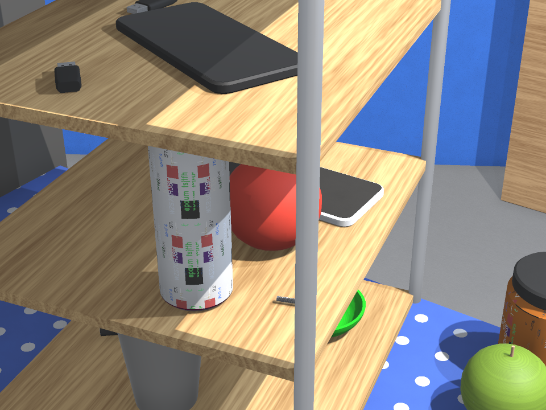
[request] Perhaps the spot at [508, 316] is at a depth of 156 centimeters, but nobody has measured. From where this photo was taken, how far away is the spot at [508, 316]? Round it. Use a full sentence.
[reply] The spot at [508, 316] is at a depth of 78 centimeters.
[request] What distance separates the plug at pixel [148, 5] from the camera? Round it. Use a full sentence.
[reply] The depth of the plug at pixel [148, 5] is 71 centimeters.
